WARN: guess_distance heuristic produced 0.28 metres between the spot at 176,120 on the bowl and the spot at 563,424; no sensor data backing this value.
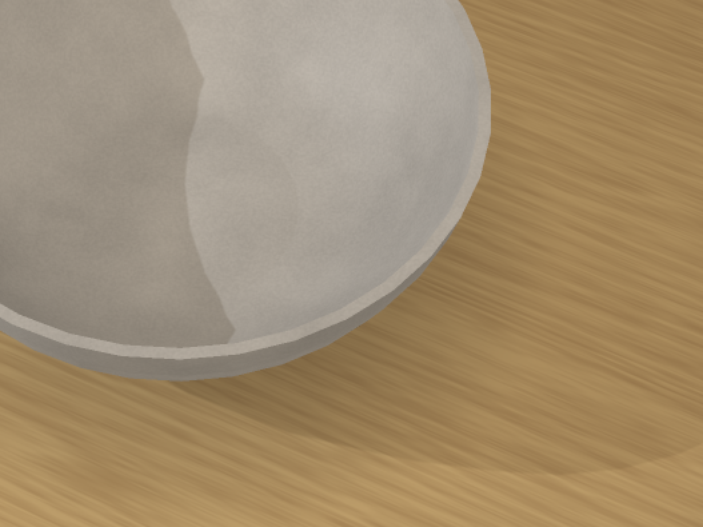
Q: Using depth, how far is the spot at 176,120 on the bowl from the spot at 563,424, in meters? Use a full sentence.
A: The straight-line distance between the spot at 176,120 on the bowl and the spot at 563,424 is 0.13 metres.
